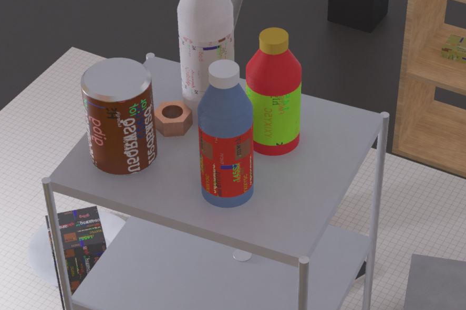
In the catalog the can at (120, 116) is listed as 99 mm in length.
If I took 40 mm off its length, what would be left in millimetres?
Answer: 59
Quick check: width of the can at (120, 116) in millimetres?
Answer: 57
